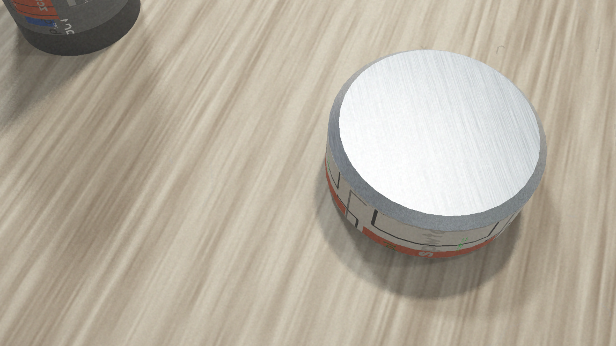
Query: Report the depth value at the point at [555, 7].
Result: ~30.5 centimeters
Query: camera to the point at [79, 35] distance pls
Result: ~27.3 centimeters
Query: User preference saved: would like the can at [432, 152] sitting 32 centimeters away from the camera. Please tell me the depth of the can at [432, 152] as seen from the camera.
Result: ~21.8 centimeters
